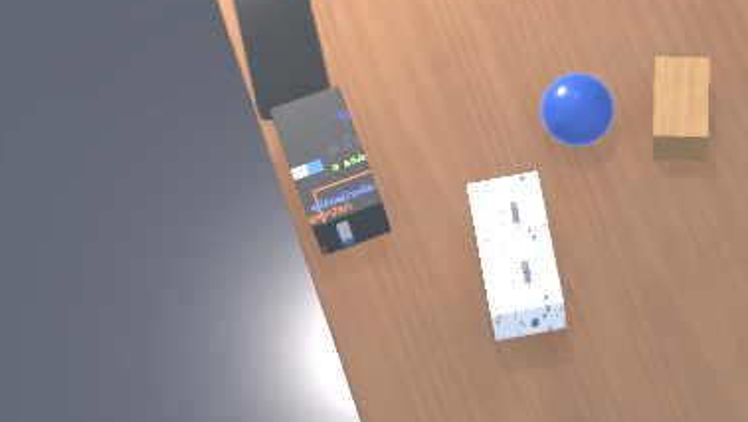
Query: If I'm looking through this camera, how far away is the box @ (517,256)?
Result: About 1.67 m from the camera.
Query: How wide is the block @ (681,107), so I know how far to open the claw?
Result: That'd be about 0.05 m.
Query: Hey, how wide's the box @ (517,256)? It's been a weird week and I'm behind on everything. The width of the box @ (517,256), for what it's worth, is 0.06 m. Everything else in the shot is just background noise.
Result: No need to estimate: it's 0.06 m.
